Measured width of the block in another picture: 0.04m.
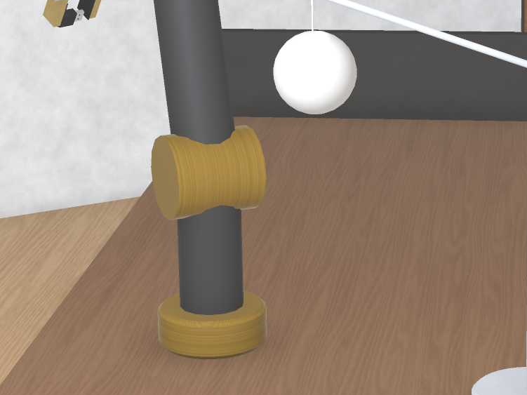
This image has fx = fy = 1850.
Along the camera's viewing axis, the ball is 1.41m out.
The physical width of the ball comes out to 0.06m.
